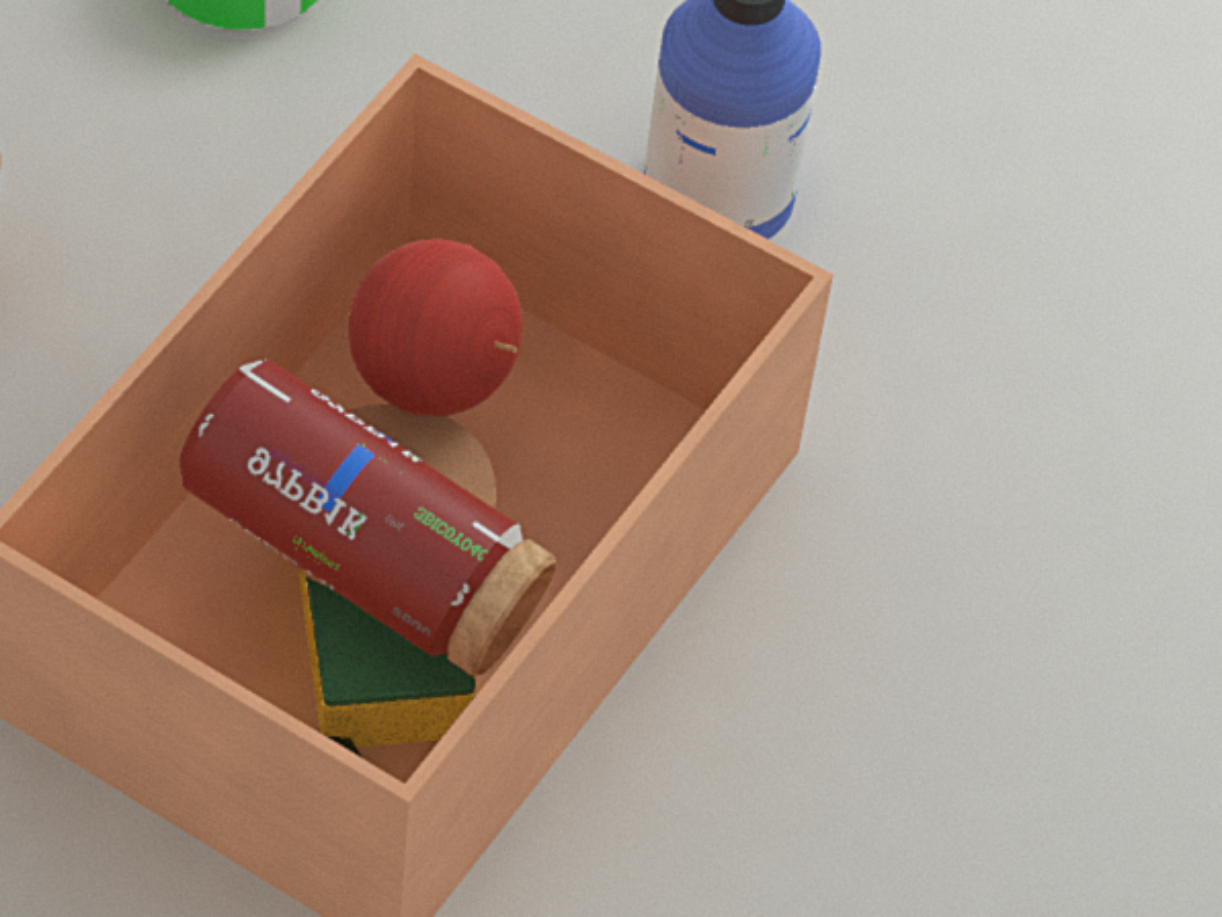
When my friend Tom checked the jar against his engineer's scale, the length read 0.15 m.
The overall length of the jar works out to 0.15 m.
